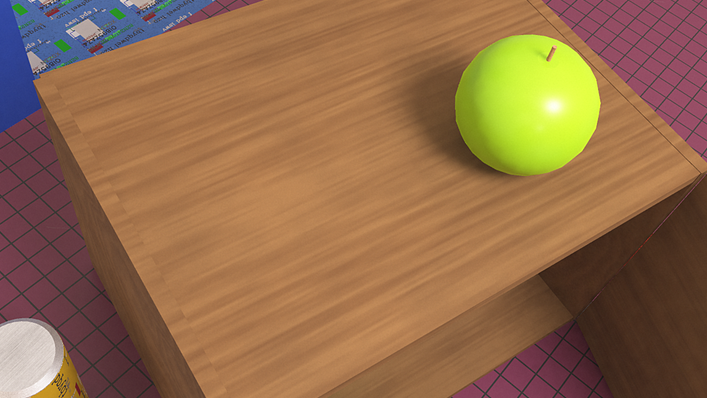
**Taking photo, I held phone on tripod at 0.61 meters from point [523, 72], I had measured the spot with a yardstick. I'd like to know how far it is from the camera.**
0.61 meters

